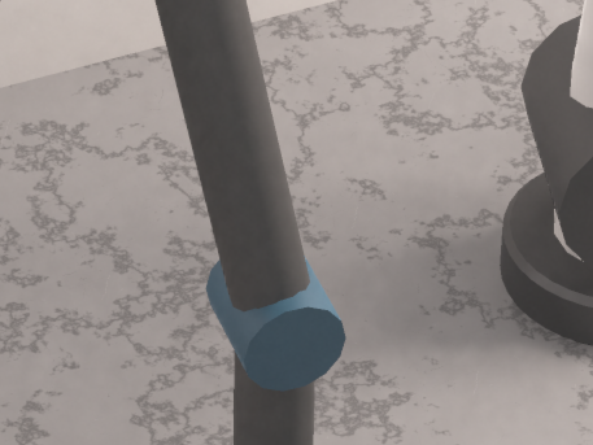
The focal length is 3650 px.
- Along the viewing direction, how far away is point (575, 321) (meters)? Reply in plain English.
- Somewhere near 2 meters.
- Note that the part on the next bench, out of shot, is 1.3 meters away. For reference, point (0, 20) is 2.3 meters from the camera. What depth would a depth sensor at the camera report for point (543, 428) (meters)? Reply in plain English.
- That's 2.1 meters.
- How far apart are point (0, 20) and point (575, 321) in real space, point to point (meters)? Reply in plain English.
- 0.4 meters
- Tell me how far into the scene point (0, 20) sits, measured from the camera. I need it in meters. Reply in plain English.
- That's 2.3 meters.
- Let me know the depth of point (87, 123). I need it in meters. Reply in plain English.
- That's 2.3 meters.
